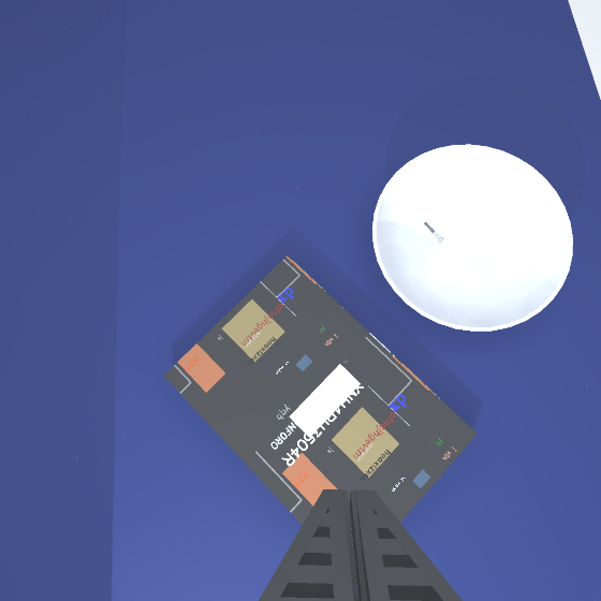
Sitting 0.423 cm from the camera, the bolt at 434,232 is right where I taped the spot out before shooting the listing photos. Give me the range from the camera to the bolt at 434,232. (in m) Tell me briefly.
Roughly 0.423 m. The 0.423 cm figure must have the wrong number or unit.
